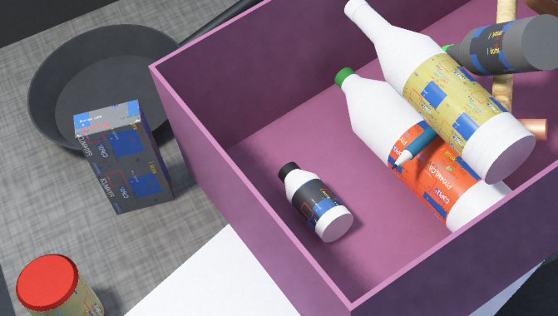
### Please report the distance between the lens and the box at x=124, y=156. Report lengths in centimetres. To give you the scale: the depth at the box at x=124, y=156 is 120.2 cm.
120.2 cm

